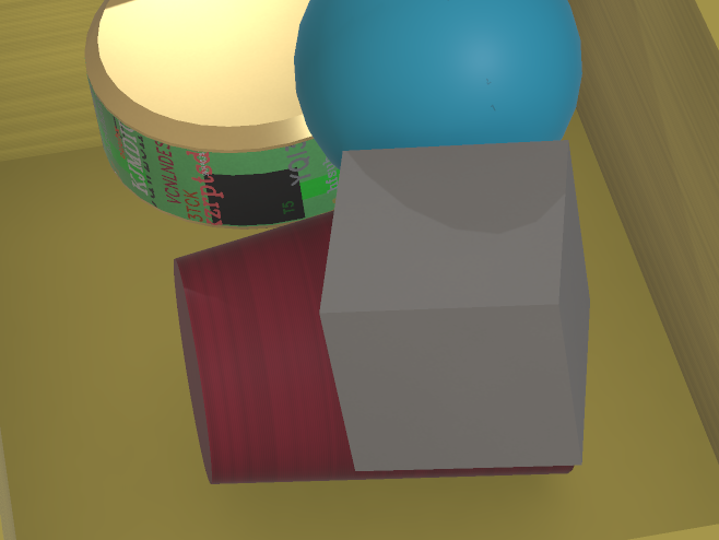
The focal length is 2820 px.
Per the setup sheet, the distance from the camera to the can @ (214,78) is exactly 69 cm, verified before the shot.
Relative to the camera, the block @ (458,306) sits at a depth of 58.5 cm.
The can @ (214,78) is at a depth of 69 cm.
